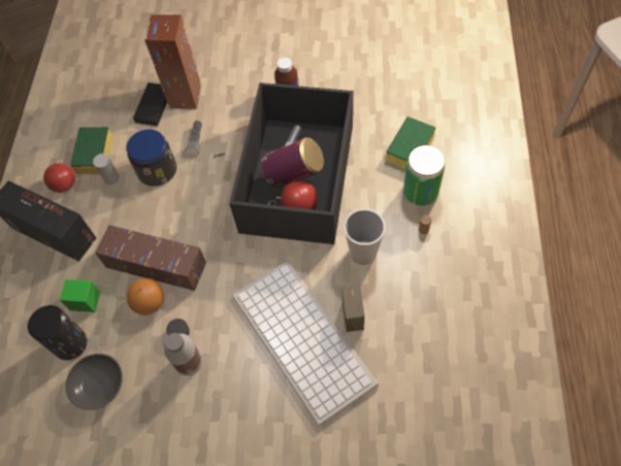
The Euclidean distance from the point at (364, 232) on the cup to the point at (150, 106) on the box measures 59 centimetres.
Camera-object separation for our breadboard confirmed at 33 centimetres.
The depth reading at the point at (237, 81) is 154 centimetres.
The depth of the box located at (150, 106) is 149 centimetres.
